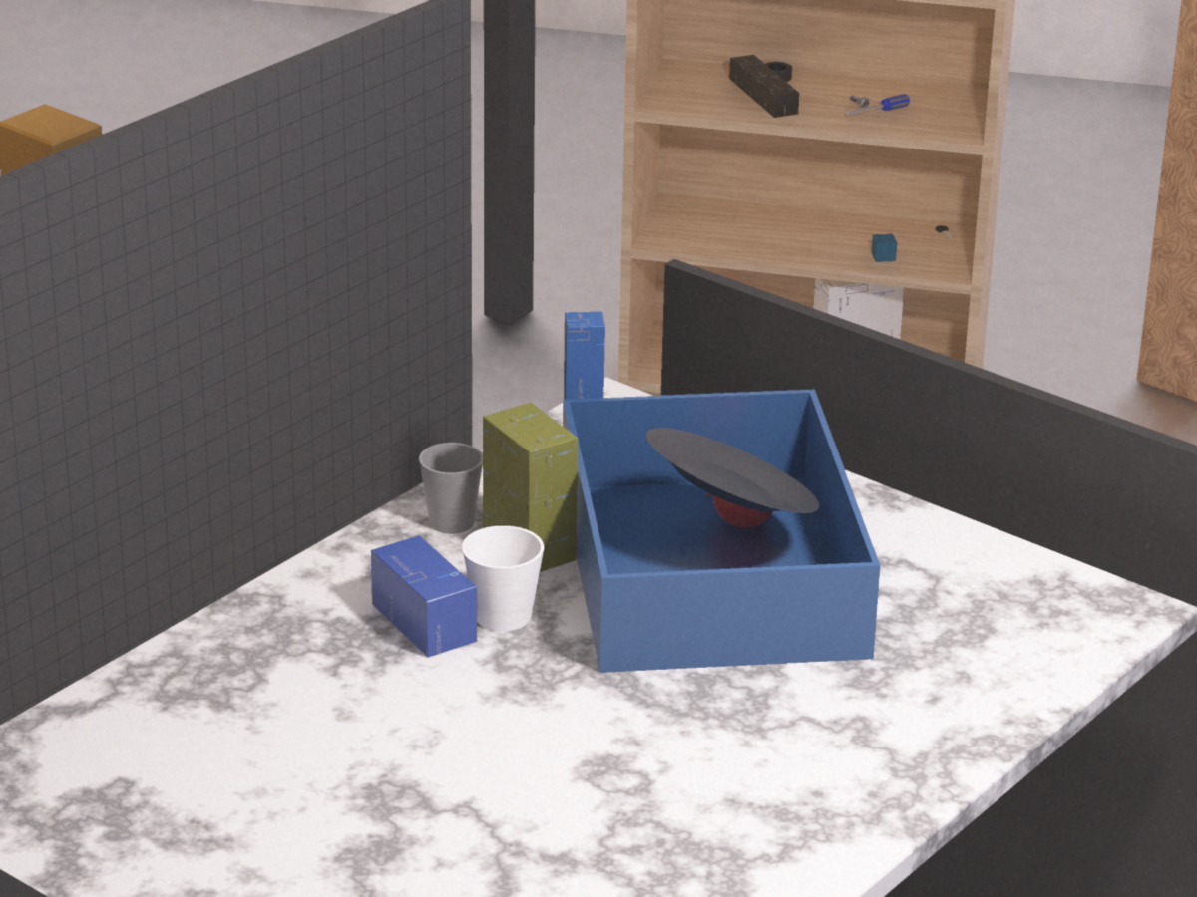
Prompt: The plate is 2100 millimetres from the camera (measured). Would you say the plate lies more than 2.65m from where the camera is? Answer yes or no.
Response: No

